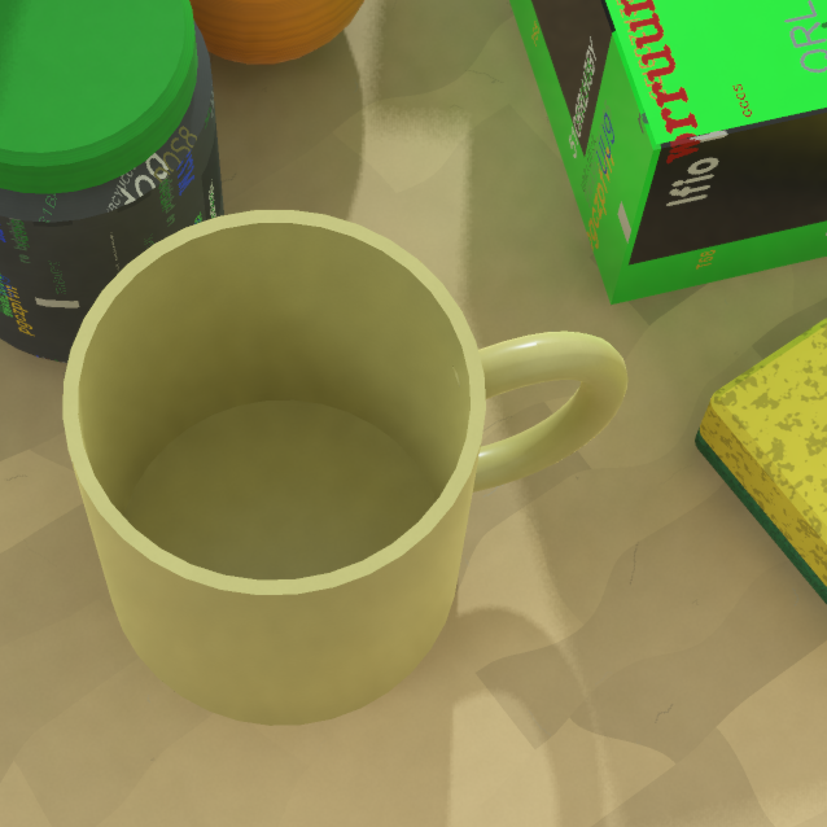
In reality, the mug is 97 mm wide.
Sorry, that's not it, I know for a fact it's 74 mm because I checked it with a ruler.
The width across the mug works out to 74 mm.
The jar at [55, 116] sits 326 mm from the camera.
